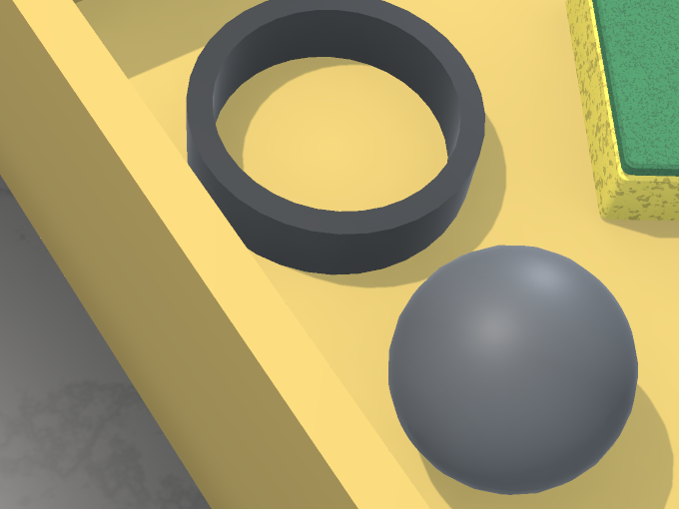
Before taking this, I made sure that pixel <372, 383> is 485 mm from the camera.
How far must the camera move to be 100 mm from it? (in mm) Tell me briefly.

It works out to 385 mm.

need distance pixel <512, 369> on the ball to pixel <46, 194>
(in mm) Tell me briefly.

Straight line: 172 mm.

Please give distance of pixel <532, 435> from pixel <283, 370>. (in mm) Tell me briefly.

Straight line: 118 mm.

